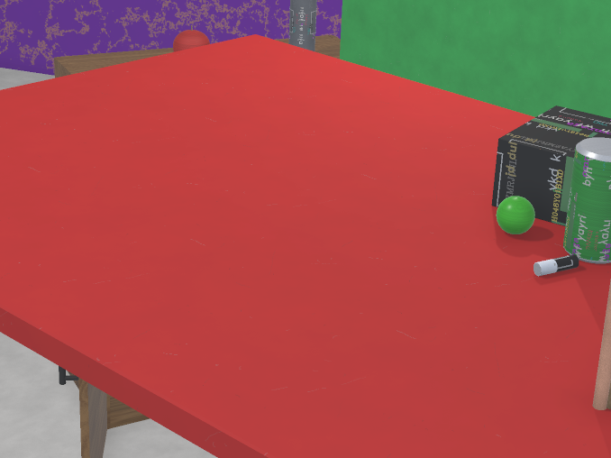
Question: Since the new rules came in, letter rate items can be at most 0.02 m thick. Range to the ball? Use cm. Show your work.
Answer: Real span ≈ 4.1 cm
Opposite edges: (497, 215), (534, 215)
Apparent span = 534 - 497 = 37 px
Focal length ≈ 1200 px
Distance from the camera = focal length × real span / apparent span = 1200 × 4.1 / 37 = 133.0 cm
